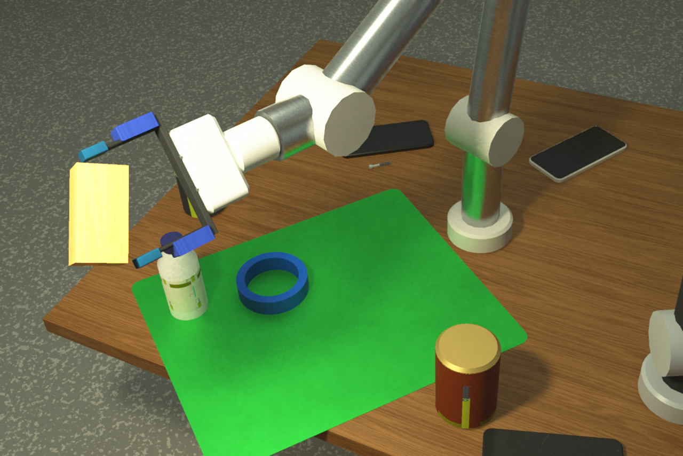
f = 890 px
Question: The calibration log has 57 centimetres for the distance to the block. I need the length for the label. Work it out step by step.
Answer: Distance from the camera ≈ 57.0 cm, as given
Edge pixels: (98, 265), (99, 163)
Span in the image = √((99 - 98)² + (265 - 163)²) = 102 px
Actual span = distance from the camera · span in the image / focal length = 57.0 · 102 / 890 = 6.5 cm
